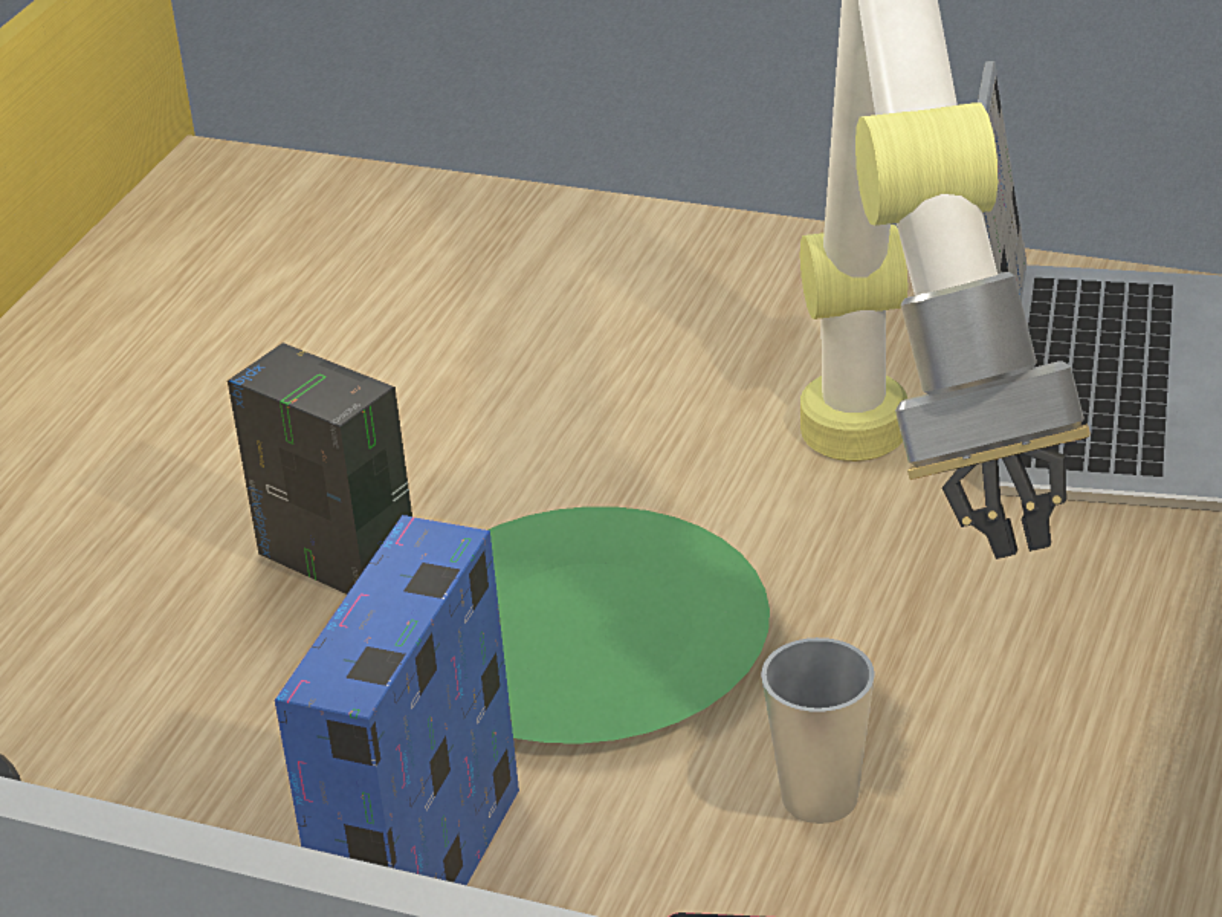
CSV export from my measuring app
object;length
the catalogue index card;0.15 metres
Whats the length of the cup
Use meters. 0.12 metres
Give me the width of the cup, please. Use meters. 0.06 metres
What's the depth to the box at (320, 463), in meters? 1.73 metres
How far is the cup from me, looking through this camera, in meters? 1.52 metres
